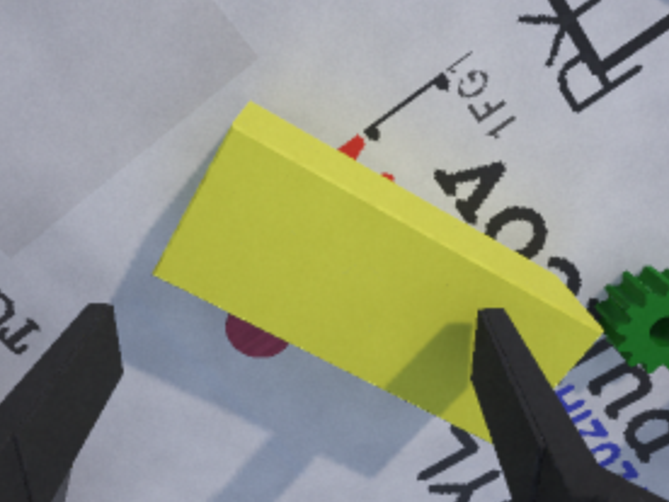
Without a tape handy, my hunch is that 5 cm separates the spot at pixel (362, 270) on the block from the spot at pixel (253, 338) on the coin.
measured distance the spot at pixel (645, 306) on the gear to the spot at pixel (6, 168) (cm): 18.4
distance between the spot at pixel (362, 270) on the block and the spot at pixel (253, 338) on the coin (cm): 5.7
